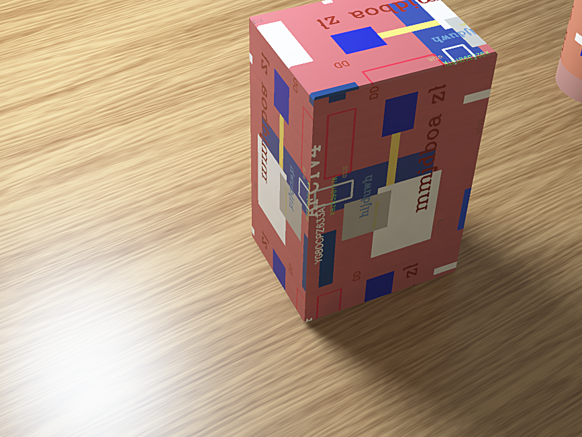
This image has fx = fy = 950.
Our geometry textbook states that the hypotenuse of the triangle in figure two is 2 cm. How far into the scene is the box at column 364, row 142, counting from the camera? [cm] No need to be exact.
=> About 37 cm.
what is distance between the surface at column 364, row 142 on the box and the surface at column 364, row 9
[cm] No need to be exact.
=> approx 6 cm
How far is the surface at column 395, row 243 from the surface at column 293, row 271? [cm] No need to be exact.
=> About 5 cm apart.
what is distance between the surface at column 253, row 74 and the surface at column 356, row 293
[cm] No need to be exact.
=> 11 cm or so.
